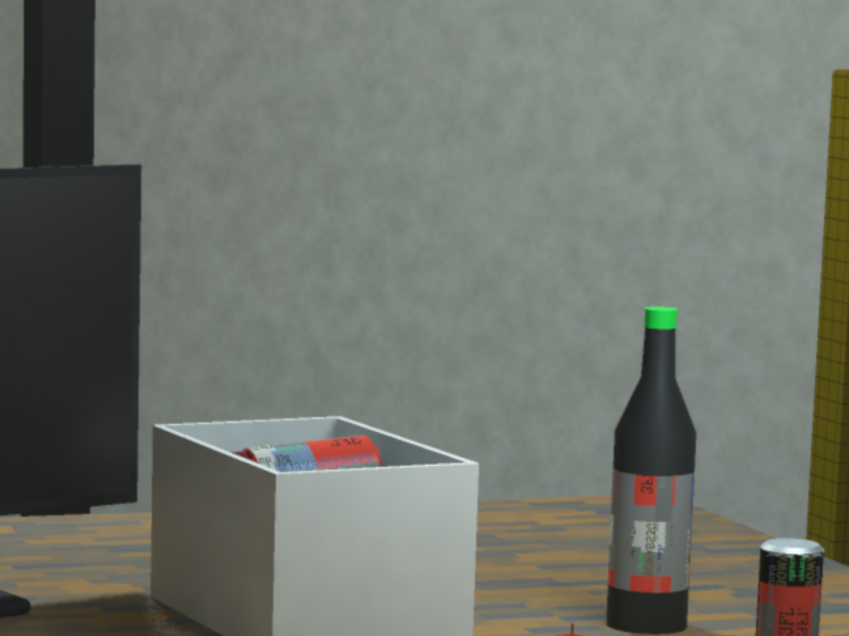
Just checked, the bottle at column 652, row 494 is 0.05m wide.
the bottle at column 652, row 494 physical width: 0.05m
